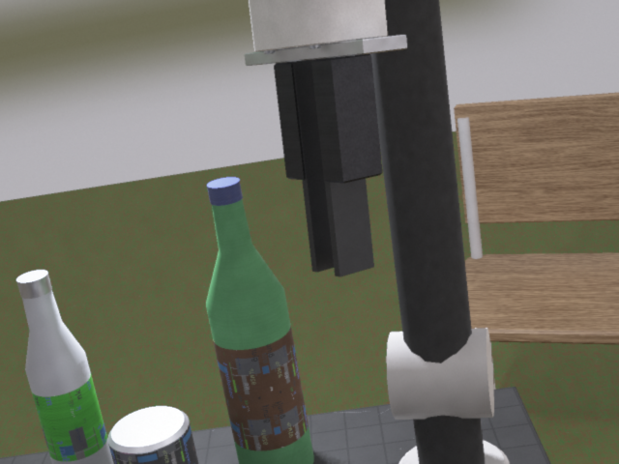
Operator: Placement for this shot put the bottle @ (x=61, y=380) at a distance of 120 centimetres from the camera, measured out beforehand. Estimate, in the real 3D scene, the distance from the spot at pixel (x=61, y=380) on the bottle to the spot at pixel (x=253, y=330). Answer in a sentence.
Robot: The Euclidean distance from the spot at pixel (x=61, y=380) on the bottle to the spot at pixel (x=253, y=330) measures 27.3 centimetres.
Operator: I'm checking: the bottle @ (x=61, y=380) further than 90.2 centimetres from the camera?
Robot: yes
